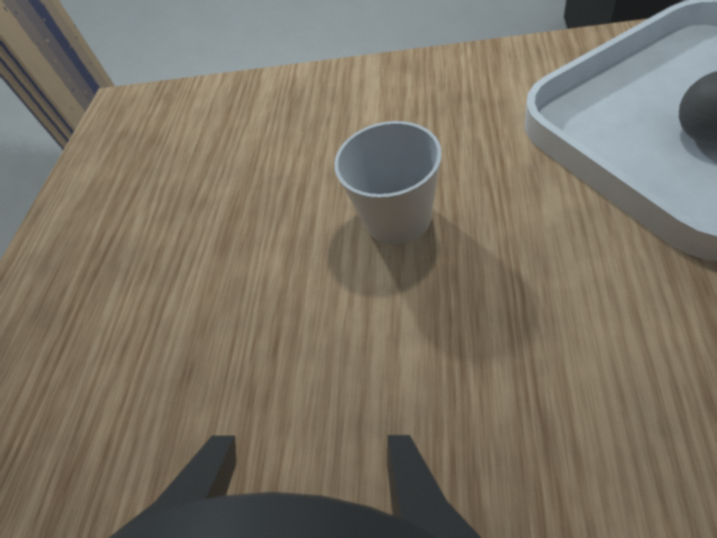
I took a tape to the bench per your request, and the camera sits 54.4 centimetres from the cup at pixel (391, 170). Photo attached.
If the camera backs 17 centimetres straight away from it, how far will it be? 71.4 centimetres
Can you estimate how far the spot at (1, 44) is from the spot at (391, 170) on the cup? 152.2 centimetres
